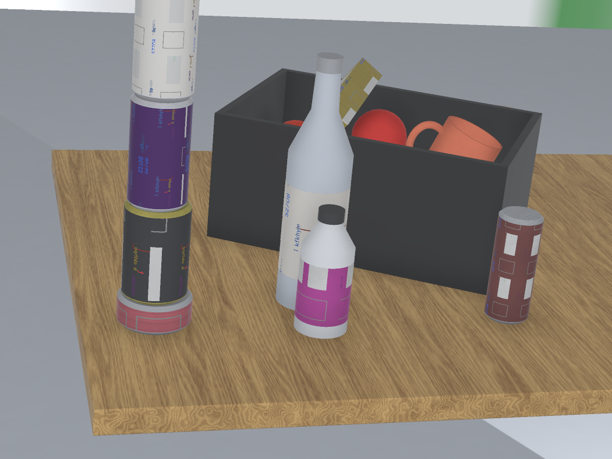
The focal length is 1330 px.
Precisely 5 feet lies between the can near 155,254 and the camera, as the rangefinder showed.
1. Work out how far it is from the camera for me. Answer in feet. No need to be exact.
5 feet
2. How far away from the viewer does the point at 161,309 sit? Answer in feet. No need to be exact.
approx. 5 feet
